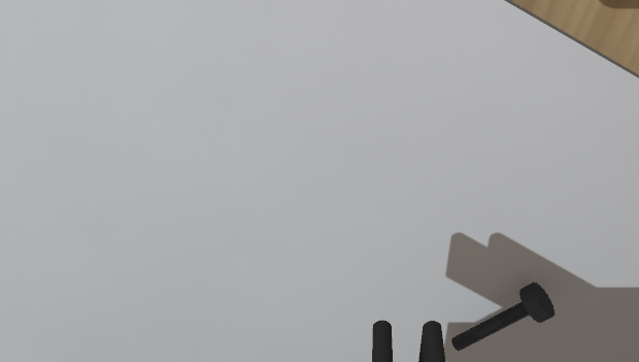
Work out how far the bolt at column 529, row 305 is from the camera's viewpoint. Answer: I'd estimate 17.4 cm.
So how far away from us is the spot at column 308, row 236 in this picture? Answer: 17.2 cm, roughly.
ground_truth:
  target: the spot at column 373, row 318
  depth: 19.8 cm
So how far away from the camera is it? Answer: 19.8 cm.
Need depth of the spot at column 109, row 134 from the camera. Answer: 15 cm from the camera.
